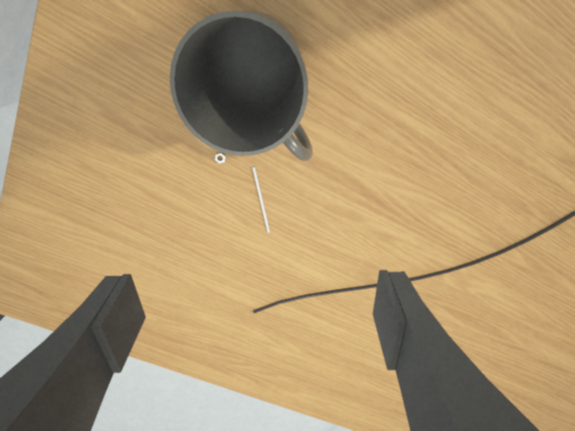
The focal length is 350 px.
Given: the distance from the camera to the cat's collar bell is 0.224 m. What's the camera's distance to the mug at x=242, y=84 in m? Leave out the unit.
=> 0.325
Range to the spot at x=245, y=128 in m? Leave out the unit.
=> 0.293
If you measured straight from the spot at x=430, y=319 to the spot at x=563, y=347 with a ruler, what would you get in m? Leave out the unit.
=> 0.623
